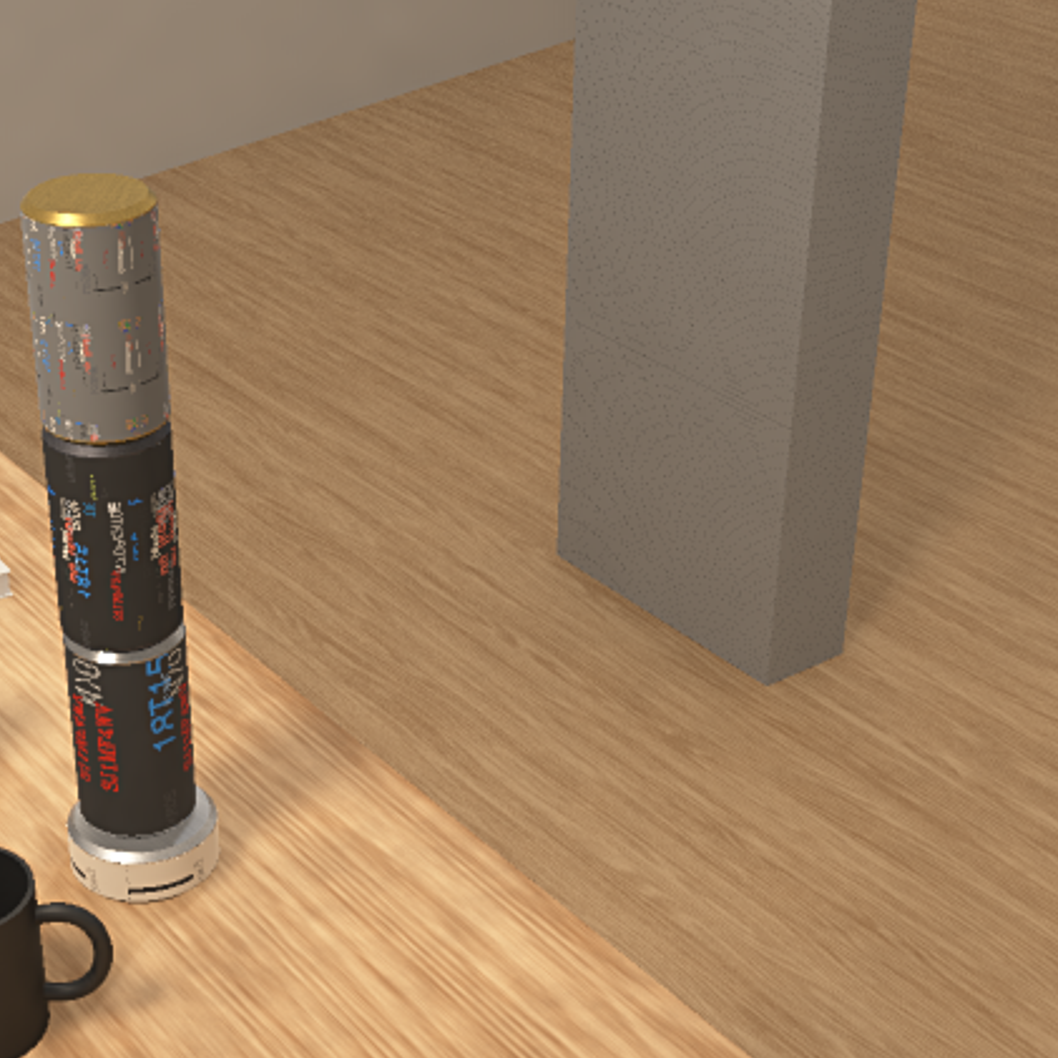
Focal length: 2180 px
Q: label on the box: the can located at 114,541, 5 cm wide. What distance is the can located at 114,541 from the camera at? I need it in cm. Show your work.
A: Physical size = 5.0 cm (from the question)
Edges: (54, 542), (177, 534)
Size in pixels = √((177 − 54)² + (542 − 534)²) = 123 px
Depth = focal length × physical size ÷ size in pixels = 2180 × 5.0 ÷ 123 = 88.6 cm
